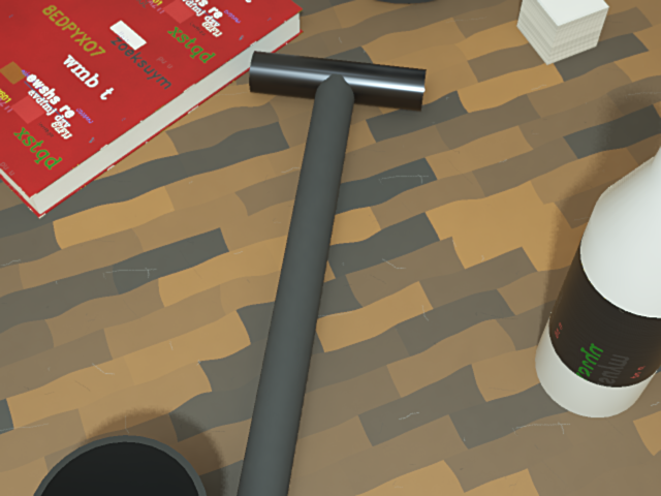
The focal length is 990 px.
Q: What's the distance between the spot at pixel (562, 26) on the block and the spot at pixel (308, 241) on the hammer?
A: 22.2 centimetres.
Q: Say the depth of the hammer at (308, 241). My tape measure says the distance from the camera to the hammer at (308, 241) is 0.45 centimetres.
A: I think there's been a mix-up: it looks like 55.3 centimetres, not 0.45 centimetres.
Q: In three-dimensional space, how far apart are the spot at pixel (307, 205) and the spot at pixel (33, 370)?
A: 17.7 centimetres.
